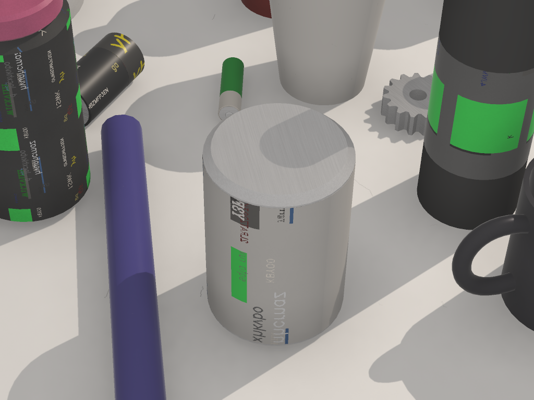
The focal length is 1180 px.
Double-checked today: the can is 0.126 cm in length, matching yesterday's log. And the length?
It looks closer to 0.126 m, so I'd double-check that 0.126 cm.
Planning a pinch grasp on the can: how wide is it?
~0.072 m
